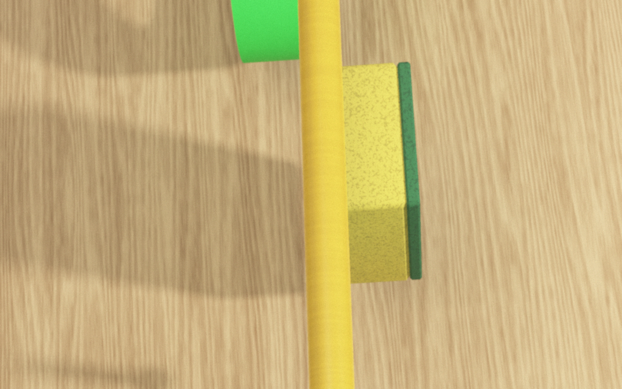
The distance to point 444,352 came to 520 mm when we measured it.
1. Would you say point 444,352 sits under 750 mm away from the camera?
yes
